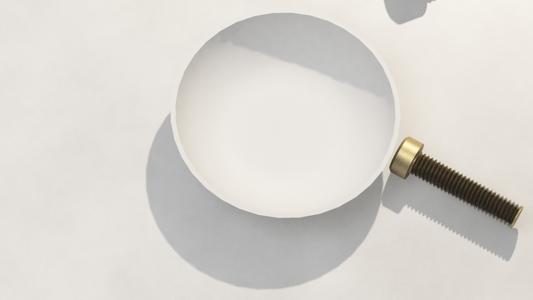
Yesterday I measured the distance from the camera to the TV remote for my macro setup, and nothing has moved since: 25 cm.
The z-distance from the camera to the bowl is 118.7 cm.
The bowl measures 13.9 cm across.
